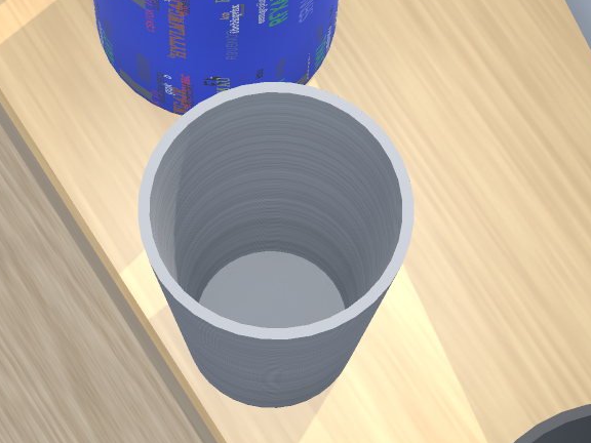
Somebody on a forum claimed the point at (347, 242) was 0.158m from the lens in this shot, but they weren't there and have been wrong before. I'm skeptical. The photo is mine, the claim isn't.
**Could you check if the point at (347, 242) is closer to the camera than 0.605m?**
Nope

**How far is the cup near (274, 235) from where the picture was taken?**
About 0.739m.

